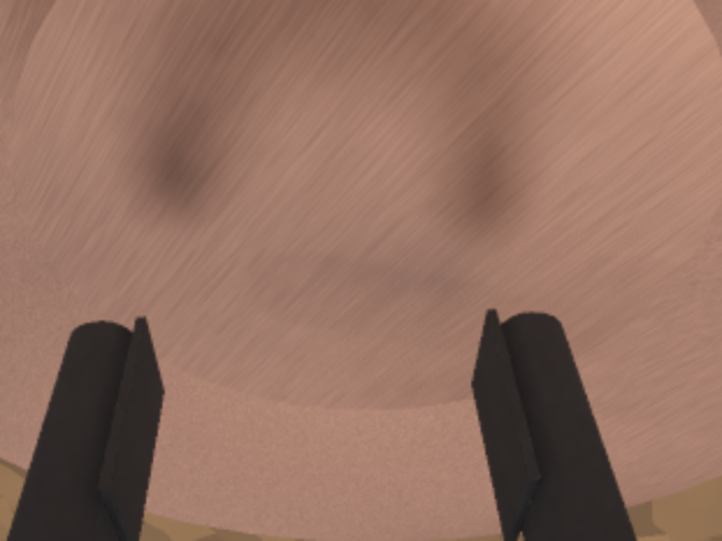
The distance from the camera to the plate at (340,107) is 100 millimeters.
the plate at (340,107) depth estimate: 100 millimeters
